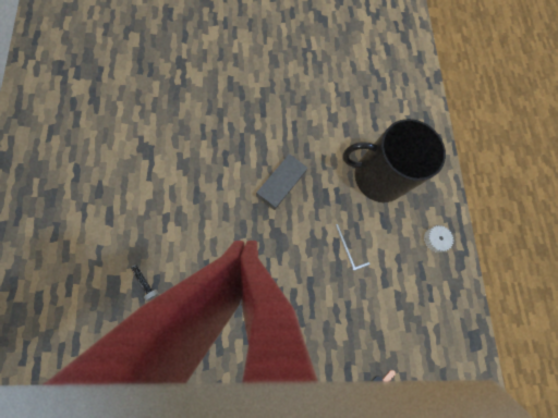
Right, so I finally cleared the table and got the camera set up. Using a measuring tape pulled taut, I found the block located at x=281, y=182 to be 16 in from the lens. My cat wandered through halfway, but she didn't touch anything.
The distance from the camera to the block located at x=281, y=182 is 16 in.
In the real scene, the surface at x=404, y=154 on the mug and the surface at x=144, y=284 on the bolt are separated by 14.5 in, point to point.
